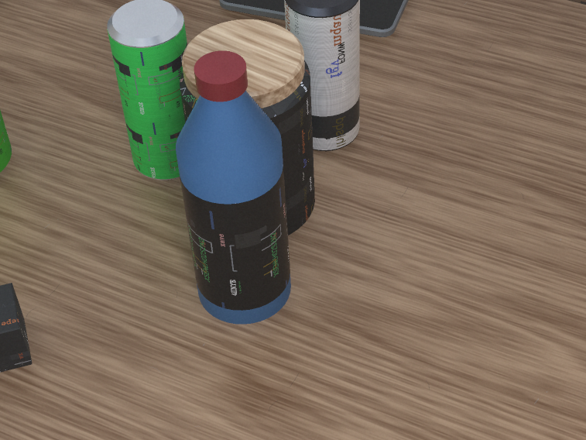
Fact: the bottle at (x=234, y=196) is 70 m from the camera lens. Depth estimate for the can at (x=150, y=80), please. That's 81.4 cm.
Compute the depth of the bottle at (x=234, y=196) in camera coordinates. 70 m can't be right. It looks like about 70.2 cm.
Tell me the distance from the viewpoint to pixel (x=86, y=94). Its depth is about 96.3 cm.
